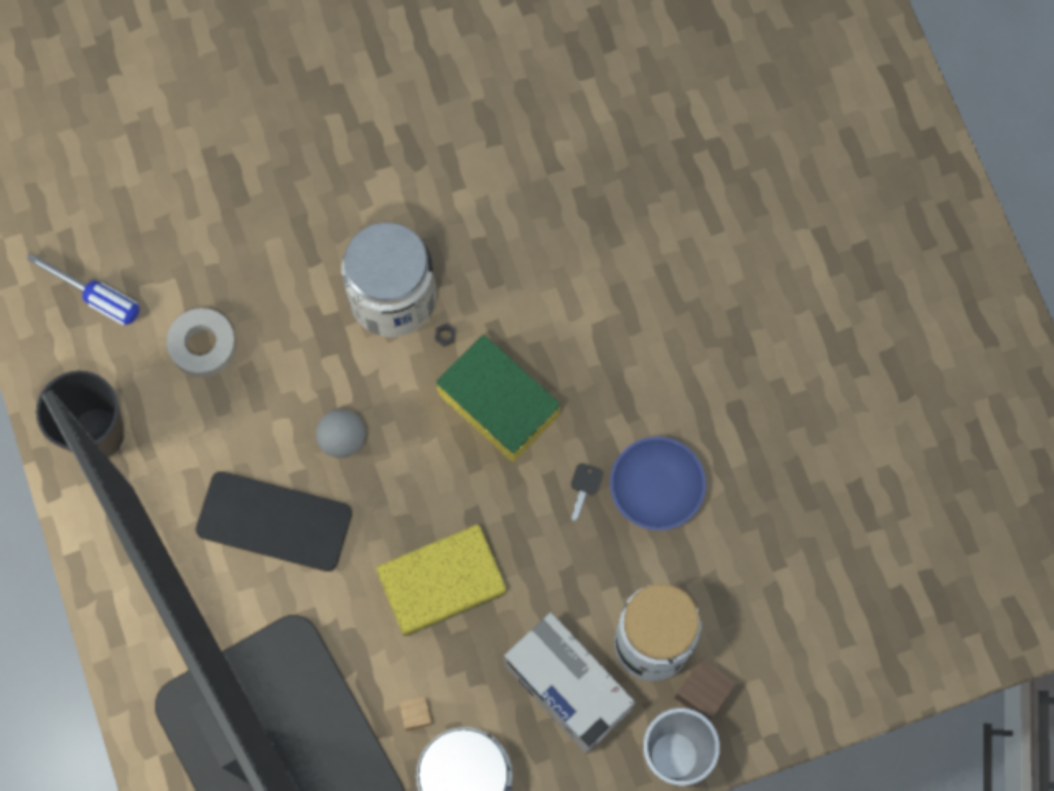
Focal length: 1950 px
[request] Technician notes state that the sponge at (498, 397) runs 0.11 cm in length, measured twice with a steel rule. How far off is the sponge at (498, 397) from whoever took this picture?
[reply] 1.88 metres.
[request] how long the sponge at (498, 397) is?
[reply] About 0.11 metres, going by the photo. Is 0.11 cm a typo?
